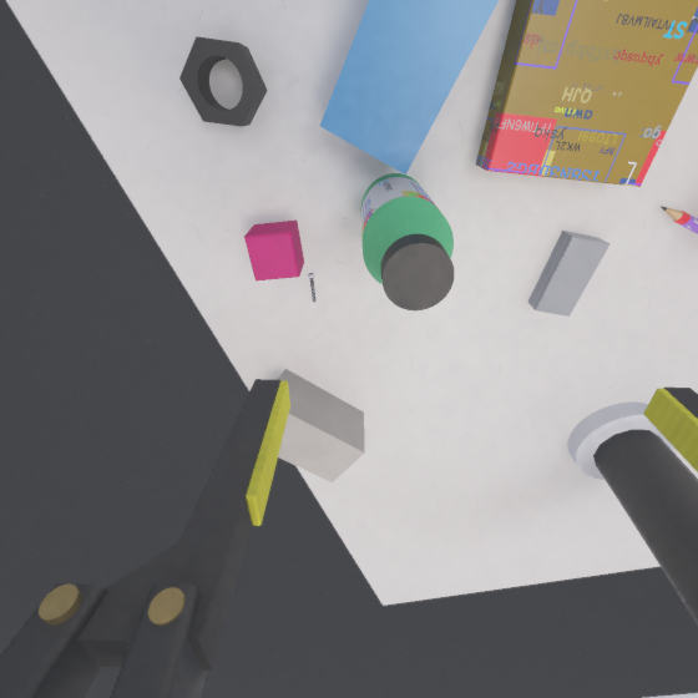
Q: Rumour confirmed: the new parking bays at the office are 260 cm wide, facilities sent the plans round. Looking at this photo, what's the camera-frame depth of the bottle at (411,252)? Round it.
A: Roughly 15 cm
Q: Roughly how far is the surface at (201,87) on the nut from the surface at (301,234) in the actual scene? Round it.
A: Roughly 10 cm
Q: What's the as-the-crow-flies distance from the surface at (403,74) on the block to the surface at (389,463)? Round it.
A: Roughly 34 cm
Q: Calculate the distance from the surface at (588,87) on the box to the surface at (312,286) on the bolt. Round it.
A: Roughly 20 cm
